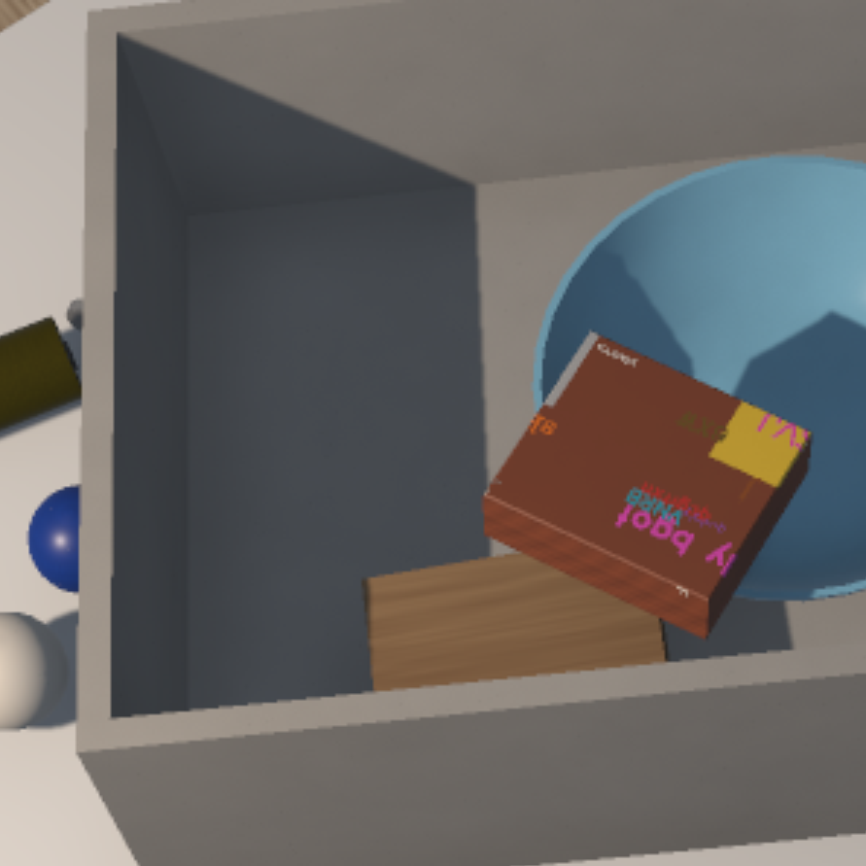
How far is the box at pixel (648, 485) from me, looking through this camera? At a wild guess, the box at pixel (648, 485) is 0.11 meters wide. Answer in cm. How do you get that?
Real size ≈ 8.9 cm
Endpoints: (529, 427), (764, 538)
Size in the image = √((764 - 529)² + (538 - 427)²) = 260 px
Focal length ≈ 3900 px
Distance from the camera = focal length × real size / size in the image = 3900 × 8.9 / 260 = 133.5 cm
